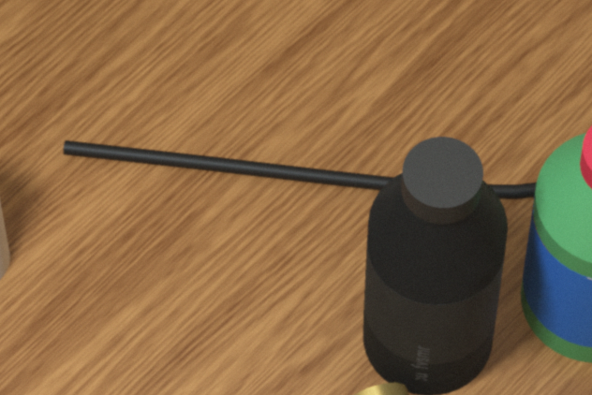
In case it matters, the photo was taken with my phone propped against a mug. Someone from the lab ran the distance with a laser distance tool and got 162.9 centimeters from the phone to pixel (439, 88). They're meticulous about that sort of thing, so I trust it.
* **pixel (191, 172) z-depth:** 160.5 centimeters
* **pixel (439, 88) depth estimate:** 162.9 centimeters
